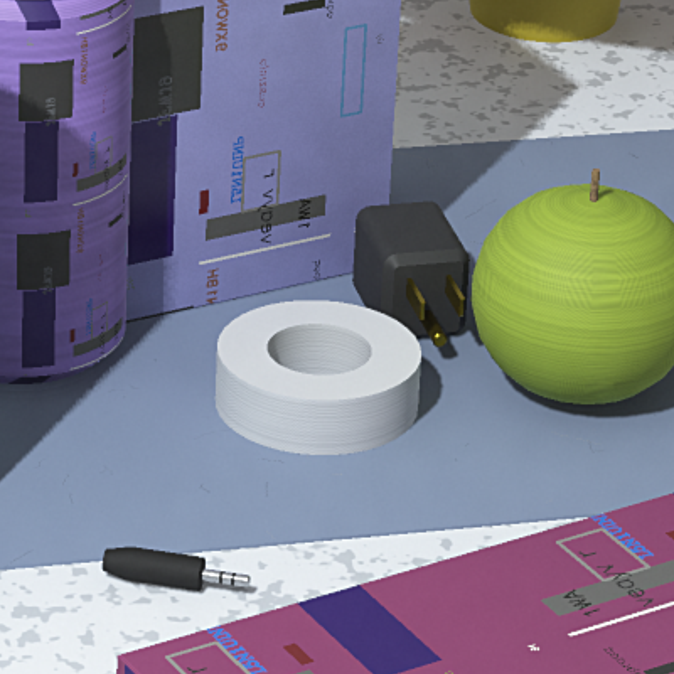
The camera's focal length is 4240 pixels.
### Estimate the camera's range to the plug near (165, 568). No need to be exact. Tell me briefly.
Roughly 120 centimetres from the viewpoint.

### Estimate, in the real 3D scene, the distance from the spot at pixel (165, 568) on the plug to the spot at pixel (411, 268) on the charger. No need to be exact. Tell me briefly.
They're about 17 centimetres apart.

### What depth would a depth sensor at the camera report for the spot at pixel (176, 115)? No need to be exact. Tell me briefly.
The spot at pixel (176, 115) sits about 131 centimetres away.

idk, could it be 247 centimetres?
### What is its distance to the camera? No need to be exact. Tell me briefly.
I'd say 131 centimetres.

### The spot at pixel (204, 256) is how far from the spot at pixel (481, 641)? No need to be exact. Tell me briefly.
25 centimetres or so.

